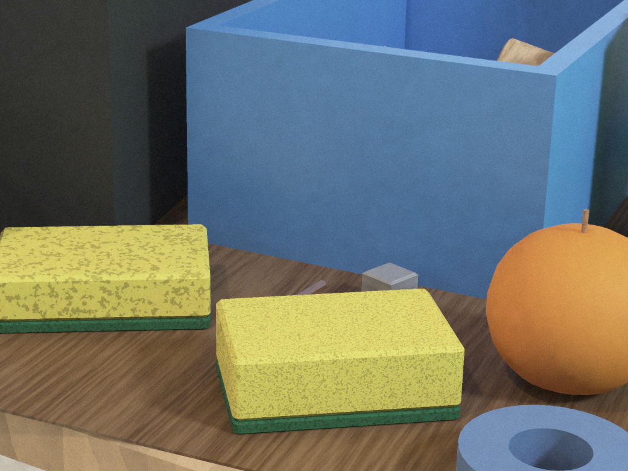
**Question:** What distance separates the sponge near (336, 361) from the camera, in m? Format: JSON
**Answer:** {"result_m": 0.582}

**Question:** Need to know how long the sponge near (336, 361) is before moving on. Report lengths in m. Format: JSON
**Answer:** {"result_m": 0.109}

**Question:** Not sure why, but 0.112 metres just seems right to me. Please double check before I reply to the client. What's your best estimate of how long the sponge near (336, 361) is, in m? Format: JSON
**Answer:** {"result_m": 0.109}

